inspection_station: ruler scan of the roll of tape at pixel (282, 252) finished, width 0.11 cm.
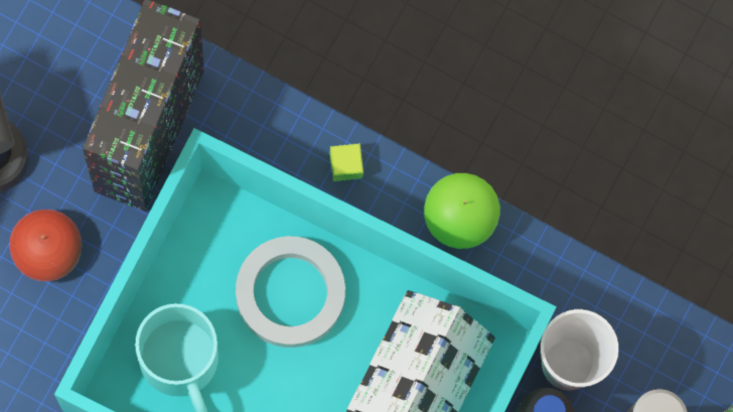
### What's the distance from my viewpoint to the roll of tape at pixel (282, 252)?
Roughly 2.92 m.

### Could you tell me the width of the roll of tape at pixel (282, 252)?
It looks closer to 0.11 m, so I'd double-check that 0.11 cm.

